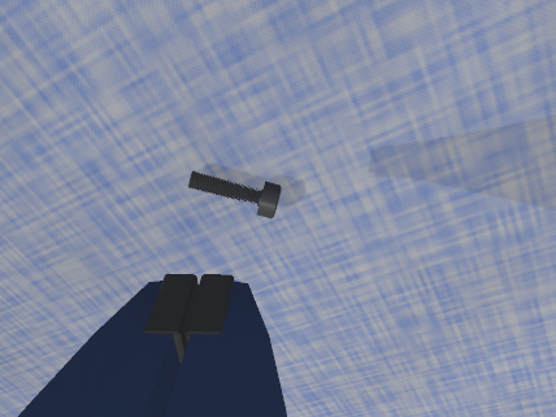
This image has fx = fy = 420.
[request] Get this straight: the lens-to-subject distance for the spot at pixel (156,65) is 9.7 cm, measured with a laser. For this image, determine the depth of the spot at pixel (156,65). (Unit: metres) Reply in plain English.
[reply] Based on your figure, 0.097 m.
